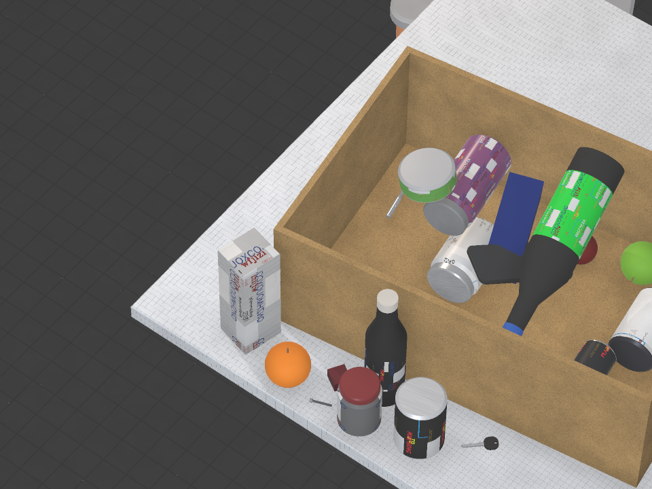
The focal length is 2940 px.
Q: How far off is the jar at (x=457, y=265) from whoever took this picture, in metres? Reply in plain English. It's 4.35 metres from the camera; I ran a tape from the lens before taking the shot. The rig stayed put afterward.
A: The camera is separated from the jar at (x=457, y=265) by 4.35 metres.
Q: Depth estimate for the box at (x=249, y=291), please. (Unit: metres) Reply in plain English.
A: The box at (x=249, y=291) has a depth from the camera of 4.23 metres.
